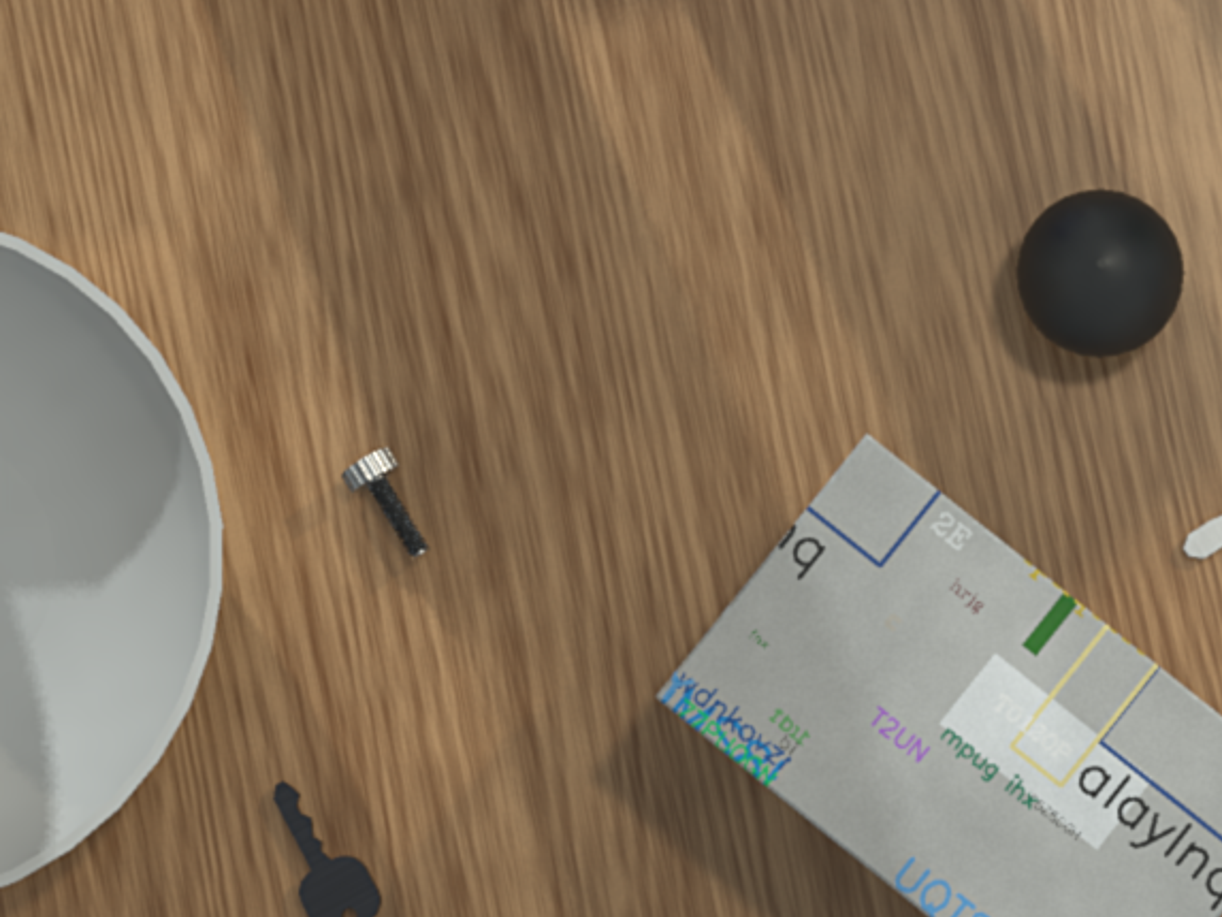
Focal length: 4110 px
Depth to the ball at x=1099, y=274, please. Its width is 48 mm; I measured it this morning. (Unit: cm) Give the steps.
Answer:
Physical size ≈ 4.8 cm (from the question)
Edges: (1018, 274), (1182, 274)
Apparent size = 1182 - 1018 = 164 px
Distance from the camera = focal length * physical size / apparent size = 4110 * 4.8 / 164 = 120.3 cm
